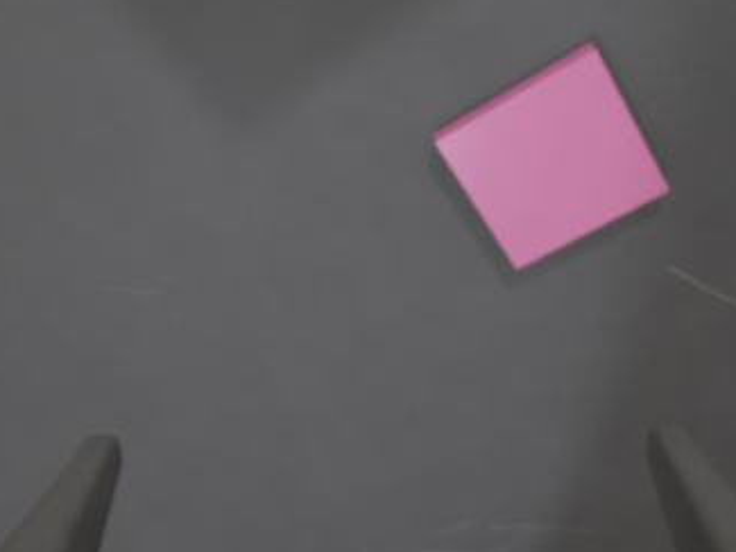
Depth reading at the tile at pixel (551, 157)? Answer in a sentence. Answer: The camera is 32.7 centimetres from the tile at pixel (551, 157).
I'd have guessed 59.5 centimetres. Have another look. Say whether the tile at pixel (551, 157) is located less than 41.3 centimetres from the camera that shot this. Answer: yes
